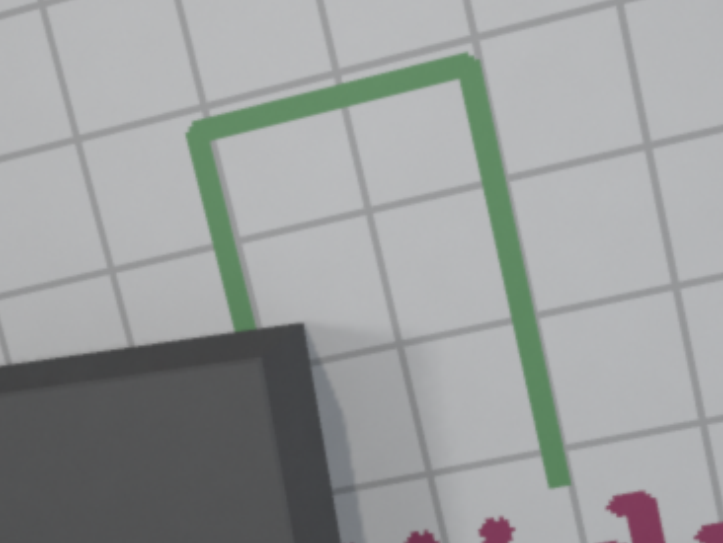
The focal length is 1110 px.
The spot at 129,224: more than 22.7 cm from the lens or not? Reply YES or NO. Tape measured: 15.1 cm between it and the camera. NO
